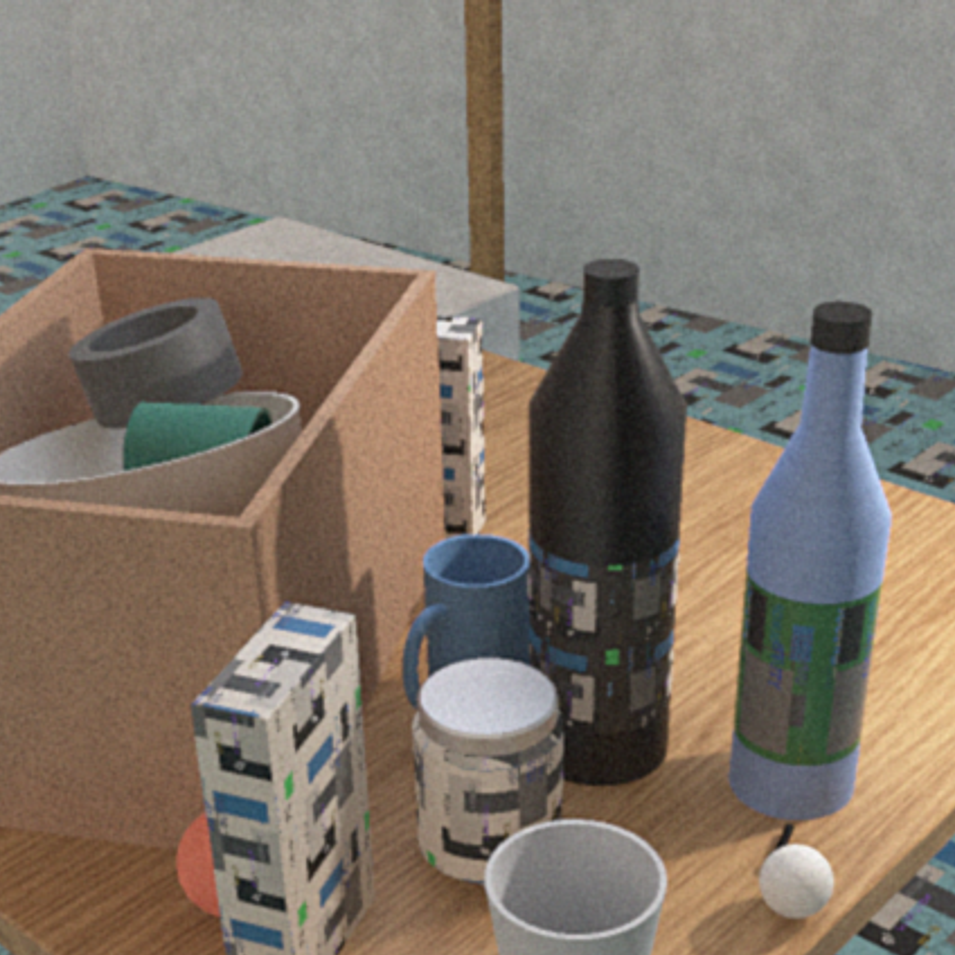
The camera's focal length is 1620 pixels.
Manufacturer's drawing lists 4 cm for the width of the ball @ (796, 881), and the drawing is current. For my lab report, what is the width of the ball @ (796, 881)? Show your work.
True size = 4.0 cm (from the question)
No estimate is needed, so the answer is 4.0 cm.
